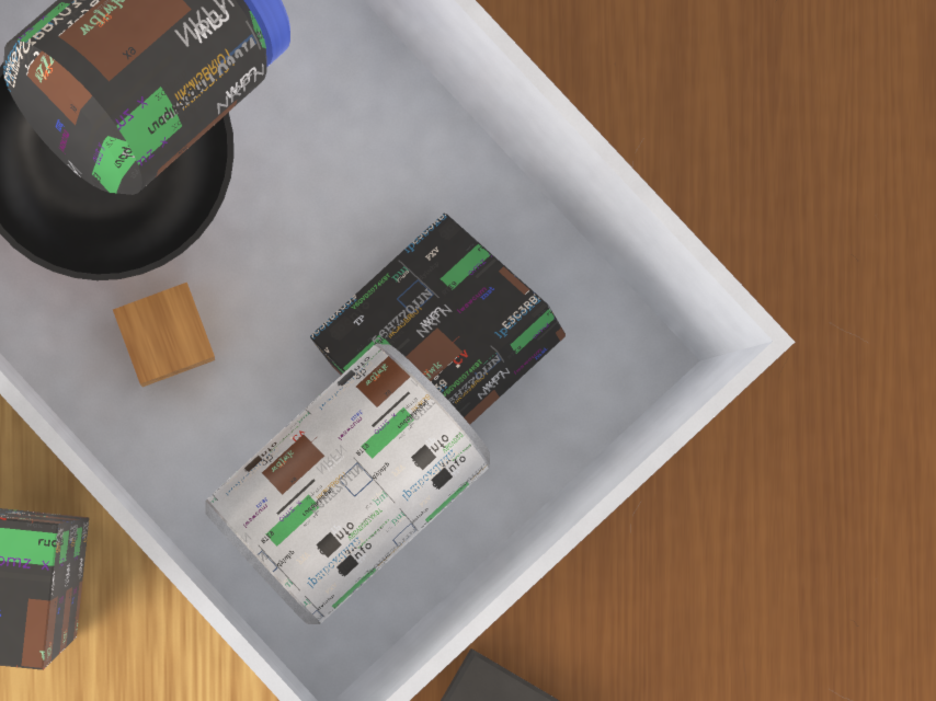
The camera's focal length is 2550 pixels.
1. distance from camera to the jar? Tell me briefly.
Its depth is about 104.5 centimeters.
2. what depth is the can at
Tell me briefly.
Close to 109 centimeters.
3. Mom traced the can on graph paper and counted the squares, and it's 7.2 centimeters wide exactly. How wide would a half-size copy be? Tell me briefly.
That would be 3.6 centimeters.
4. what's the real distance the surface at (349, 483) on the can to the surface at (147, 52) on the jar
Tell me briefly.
It comes to 20.3 centimeters.
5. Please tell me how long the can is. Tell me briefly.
10.9 centimeters.
